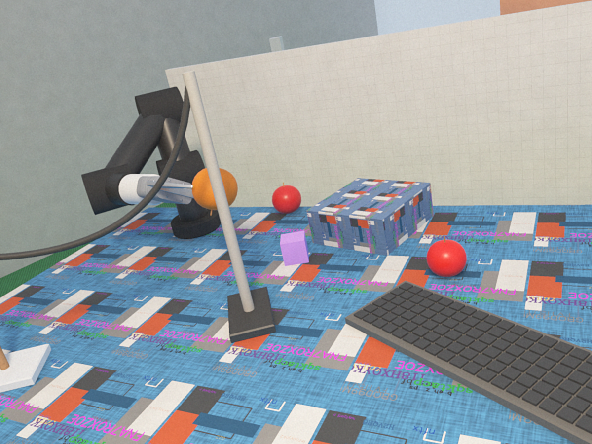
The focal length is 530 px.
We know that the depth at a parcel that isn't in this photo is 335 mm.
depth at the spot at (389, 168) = 1401 mm
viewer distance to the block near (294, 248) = 987 mm
